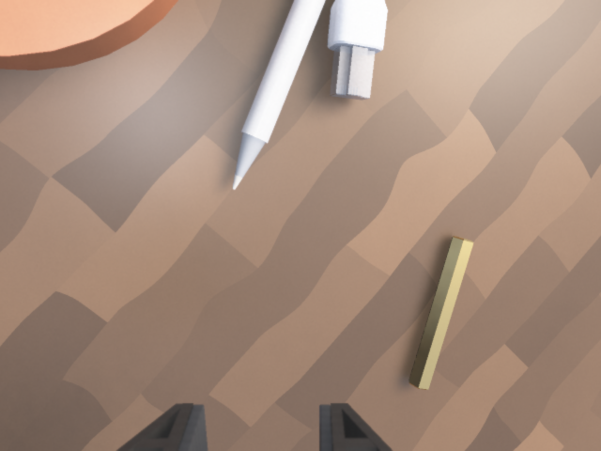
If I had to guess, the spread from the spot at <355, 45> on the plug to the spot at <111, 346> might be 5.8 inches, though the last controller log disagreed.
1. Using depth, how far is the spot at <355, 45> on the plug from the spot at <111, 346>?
4.9 inches
